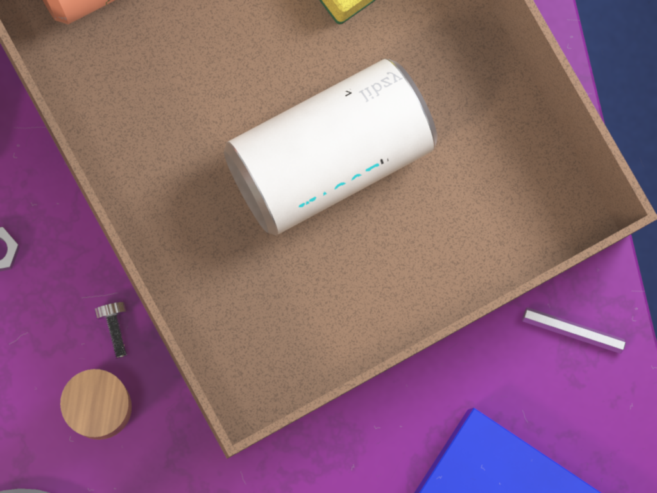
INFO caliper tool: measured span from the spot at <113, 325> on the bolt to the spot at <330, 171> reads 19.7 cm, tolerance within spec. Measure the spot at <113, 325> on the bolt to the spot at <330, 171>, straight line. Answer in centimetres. 19.7
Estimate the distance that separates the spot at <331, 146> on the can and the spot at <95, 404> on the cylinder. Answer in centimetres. 24.7
